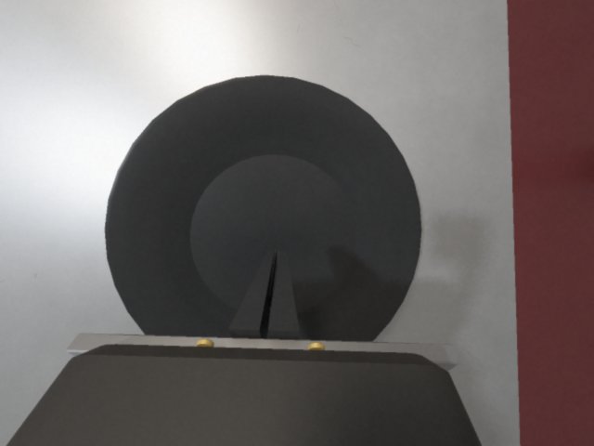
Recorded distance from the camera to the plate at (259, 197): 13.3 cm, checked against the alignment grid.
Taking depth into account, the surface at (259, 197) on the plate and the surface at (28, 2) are 15.3 cm apart.
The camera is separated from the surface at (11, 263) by 12.3 cm.
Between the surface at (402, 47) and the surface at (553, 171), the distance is 145.5 cm.
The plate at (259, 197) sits 13.3 cm from the camera.
